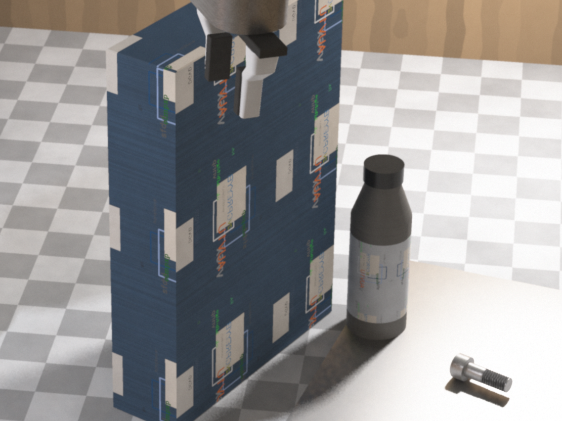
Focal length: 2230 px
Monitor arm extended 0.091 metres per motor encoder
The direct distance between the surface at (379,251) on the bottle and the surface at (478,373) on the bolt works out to 0.11 metres.
